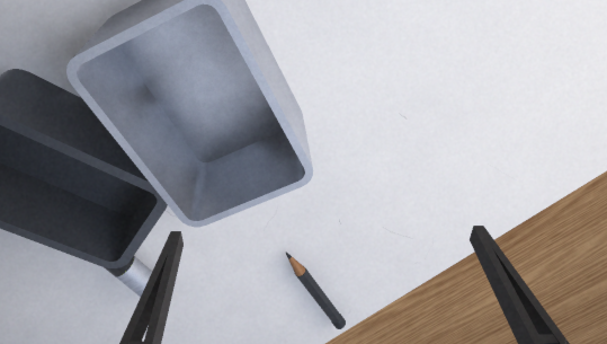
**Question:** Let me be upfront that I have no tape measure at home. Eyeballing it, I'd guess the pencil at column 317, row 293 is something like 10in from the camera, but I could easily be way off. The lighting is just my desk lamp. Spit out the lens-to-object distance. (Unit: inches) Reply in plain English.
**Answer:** In camera coordinates, the pencil at column 317, row 293 has a depth of 14in.

